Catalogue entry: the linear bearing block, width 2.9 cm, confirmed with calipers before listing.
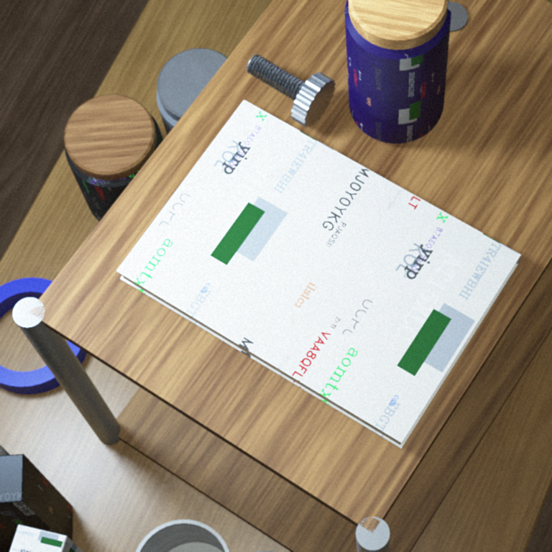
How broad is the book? Roughly 15.5 cm.
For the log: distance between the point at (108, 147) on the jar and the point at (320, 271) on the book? Estimated: 34.1 cm.
